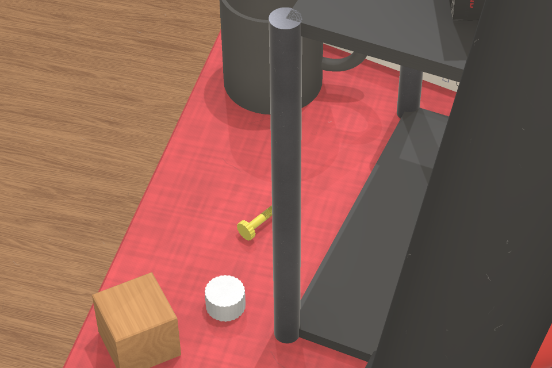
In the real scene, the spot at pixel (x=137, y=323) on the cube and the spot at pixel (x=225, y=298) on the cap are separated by 70 millimeters, point to point.
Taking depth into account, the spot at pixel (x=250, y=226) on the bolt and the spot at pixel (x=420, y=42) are 290 millimeters apart.
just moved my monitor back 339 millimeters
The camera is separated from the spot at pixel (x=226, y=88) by 1036 millimeters.
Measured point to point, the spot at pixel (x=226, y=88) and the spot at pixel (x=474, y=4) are 388 millimeters apart.
